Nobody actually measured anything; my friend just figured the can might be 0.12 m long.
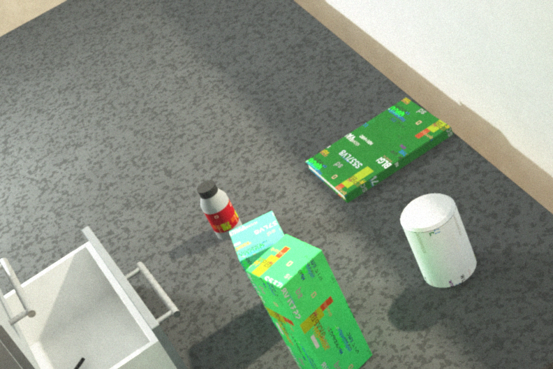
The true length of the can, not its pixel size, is 0.13 m.
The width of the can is 0.07 m.
